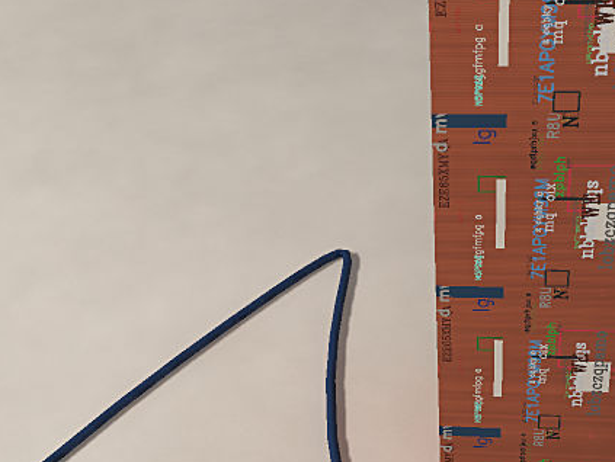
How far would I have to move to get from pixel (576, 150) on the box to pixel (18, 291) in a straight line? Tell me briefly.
Roughly 0.28 m in a straight line.

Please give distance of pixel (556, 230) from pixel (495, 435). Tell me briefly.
My estimate is 0.078 m.

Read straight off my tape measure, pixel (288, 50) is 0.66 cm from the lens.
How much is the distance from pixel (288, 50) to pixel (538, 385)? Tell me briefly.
~0.33 m

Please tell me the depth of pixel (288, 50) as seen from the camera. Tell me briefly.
I think there's been a mix-up: it looks like 0.657 m, not 0.66 cm.

